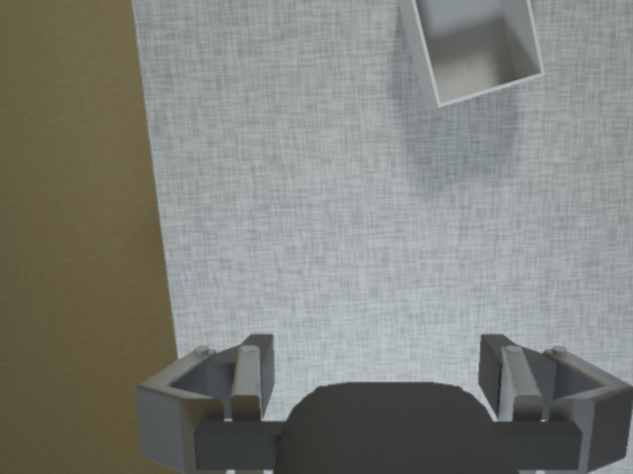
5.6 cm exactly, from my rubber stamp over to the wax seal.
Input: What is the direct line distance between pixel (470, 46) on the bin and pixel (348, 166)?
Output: roughly 17.7 cm
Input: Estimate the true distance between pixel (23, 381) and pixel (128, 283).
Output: roughly 51.6 cm
